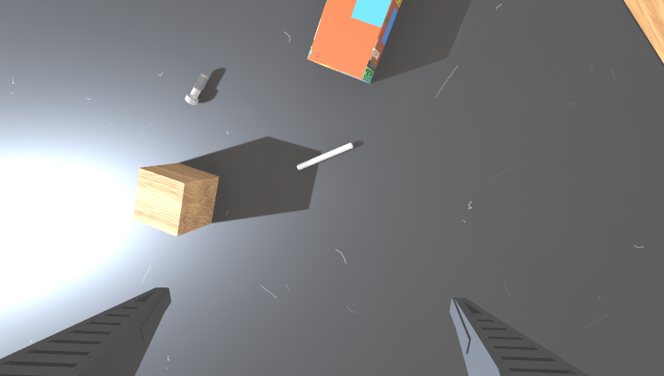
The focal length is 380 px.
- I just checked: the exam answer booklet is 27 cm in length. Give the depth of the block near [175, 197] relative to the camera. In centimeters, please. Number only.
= 35.2
